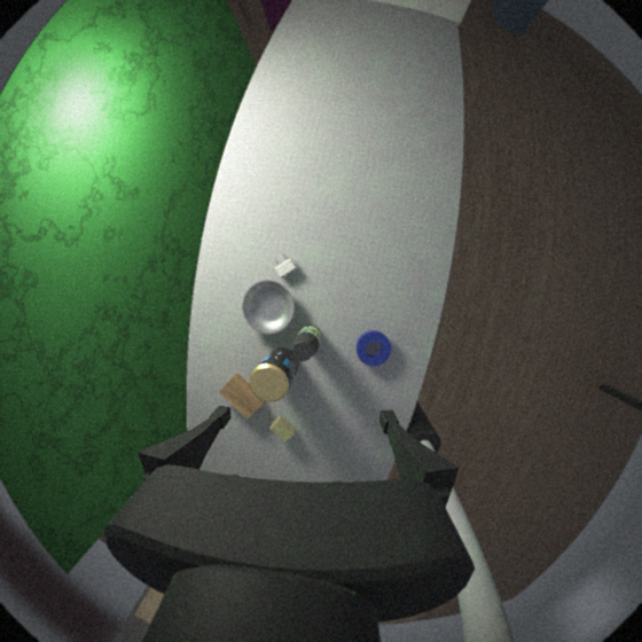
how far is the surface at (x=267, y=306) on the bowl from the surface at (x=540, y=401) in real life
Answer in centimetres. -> 201.5 centimetres
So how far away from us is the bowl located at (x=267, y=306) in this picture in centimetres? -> 51 centimetres
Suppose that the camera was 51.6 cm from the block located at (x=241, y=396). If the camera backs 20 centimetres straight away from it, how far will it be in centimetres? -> 71.6 centimetres
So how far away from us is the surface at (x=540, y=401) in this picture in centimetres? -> 140.1 centimetres
